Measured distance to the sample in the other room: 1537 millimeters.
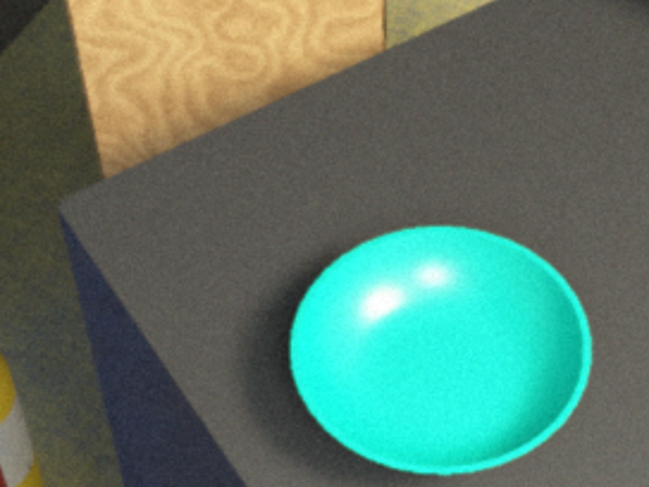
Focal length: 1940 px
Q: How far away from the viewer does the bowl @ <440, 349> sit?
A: Roughly 884 millimeters.
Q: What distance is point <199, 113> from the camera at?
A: Roughly 1098 millimeters.
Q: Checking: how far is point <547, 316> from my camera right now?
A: Roughly 876 millimeters.
